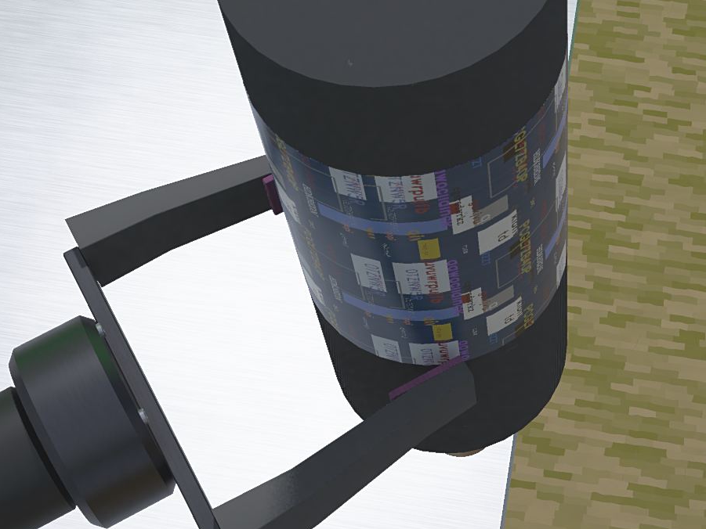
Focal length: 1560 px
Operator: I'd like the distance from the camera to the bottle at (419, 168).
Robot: 15.5 inches
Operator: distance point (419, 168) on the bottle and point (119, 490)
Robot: 6.1 inches
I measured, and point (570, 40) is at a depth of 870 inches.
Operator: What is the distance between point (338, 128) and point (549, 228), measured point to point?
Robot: 4.1 inches
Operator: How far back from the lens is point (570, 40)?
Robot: It looks closer to 37.7 inches, so I'd double-check that 870 inches.
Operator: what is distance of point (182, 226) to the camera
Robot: 21 inches
